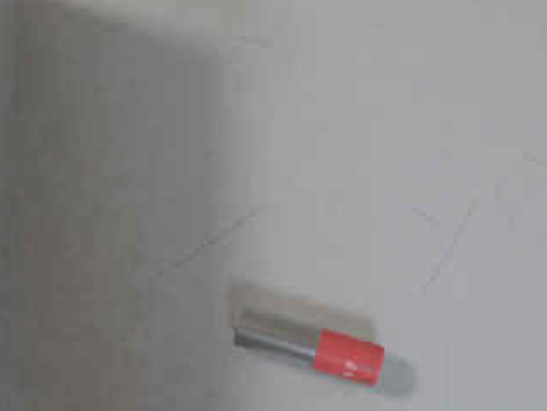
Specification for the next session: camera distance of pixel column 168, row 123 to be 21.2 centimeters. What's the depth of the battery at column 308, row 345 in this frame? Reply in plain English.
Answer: The camera is 25.2 centimeters from the battery at column 308, row 345.
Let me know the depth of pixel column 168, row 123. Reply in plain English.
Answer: It's about 29.2 centimeters away.
